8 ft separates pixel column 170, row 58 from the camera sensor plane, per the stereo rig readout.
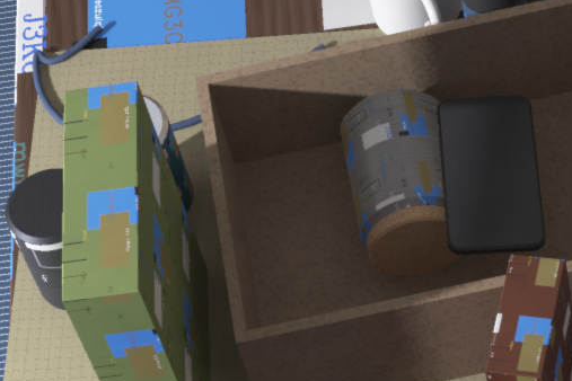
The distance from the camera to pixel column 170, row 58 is 8 ft.
